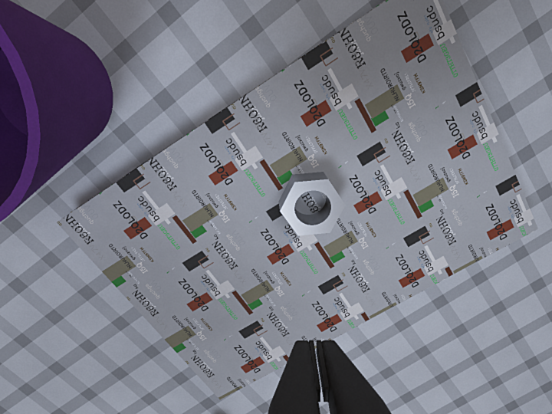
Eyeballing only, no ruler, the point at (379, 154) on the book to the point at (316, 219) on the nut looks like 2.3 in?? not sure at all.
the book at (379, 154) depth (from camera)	6.9 in.
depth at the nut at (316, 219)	6.9 in.
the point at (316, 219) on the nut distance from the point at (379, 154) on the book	1.7 in.
